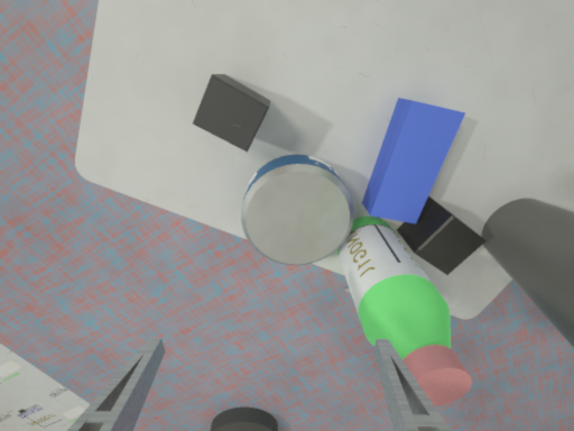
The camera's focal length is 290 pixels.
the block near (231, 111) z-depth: 16.8 cm
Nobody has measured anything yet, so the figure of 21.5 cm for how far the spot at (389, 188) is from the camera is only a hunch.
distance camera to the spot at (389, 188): 21.6 cm
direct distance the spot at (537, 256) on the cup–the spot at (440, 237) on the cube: 6.3 cm
